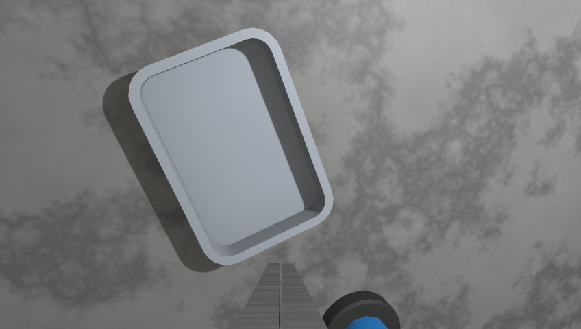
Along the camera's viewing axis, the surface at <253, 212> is 15 inches out.
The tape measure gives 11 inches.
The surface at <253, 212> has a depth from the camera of 11 inches.
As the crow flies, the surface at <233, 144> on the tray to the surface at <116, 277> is 5 inches.
